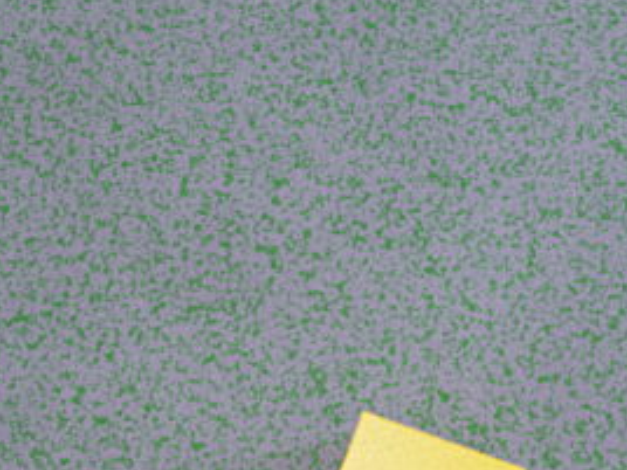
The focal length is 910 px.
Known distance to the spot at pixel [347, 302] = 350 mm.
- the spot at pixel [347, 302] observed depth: 350 mm
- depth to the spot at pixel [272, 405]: 343 mm
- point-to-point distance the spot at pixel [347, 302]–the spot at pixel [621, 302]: 104 mm
